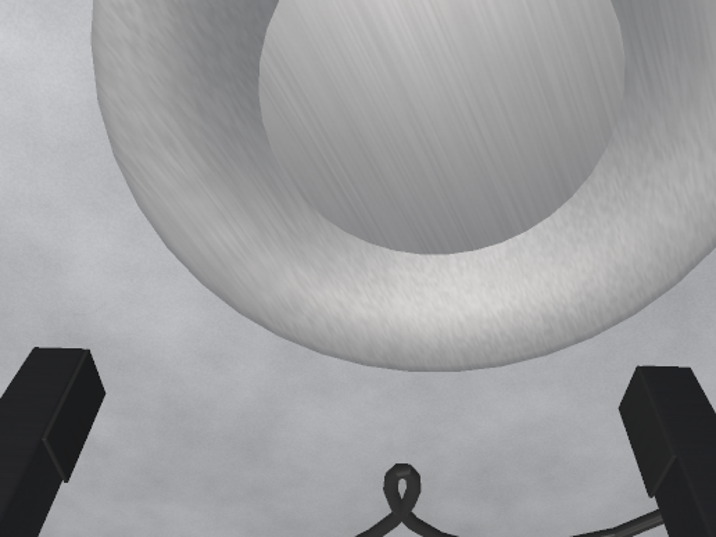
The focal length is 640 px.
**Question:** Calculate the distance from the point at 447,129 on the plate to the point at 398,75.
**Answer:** It comes to 2 cm.

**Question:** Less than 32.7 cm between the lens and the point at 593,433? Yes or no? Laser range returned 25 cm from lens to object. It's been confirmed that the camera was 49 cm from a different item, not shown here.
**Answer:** Yes

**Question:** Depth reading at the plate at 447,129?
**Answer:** It's 17.6 cm away.

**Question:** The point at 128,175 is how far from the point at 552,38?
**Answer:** I get 11.6 cm.

